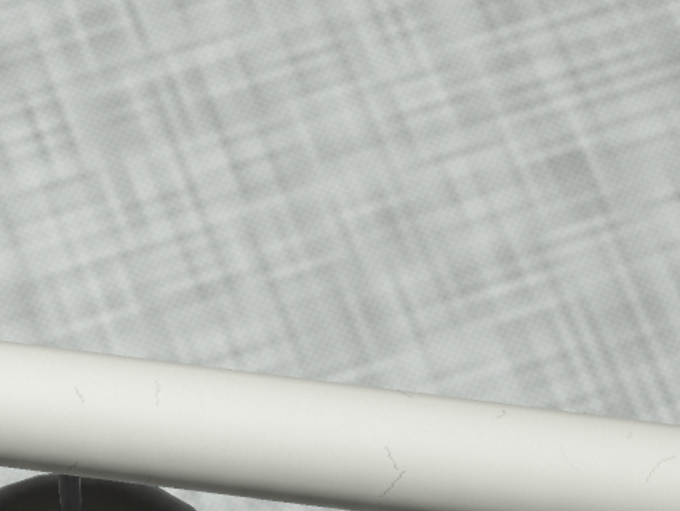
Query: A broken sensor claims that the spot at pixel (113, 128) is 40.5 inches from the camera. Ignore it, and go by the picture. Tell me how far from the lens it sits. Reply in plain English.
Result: The spot at pixel (113, 128) has a depth from the camera of 34.8 inches.
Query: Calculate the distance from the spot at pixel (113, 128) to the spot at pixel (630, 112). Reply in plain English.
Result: The Euclidean distance from the spot at pixel (113, 128) to the spot at pixel (630, 112) measures 5 inches.
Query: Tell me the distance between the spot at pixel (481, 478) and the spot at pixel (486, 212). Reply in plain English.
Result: Measured in 3D, the distance from the spot at pixel (481, 478) to the spot at pixel (486, 212) is 12.9 inches.
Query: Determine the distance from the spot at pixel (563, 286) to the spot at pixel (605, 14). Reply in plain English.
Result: The straight-line distance between the spot at pixel (563, 286) and the spot at pixel (605, 14) is 3 inches.
